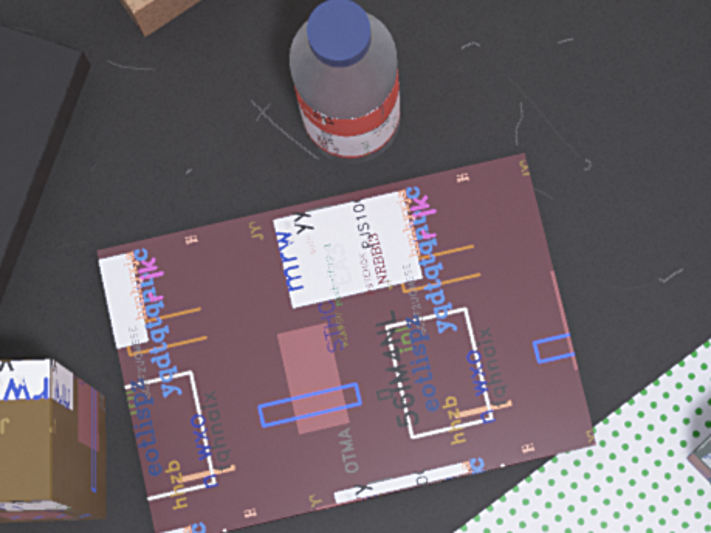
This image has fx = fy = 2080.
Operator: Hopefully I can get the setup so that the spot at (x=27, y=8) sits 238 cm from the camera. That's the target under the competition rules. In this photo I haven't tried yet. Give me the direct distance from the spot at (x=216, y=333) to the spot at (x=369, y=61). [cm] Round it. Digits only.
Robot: 19
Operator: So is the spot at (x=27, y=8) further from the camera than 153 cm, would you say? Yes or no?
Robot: no
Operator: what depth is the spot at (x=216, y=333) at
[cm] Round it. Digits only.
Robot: 111
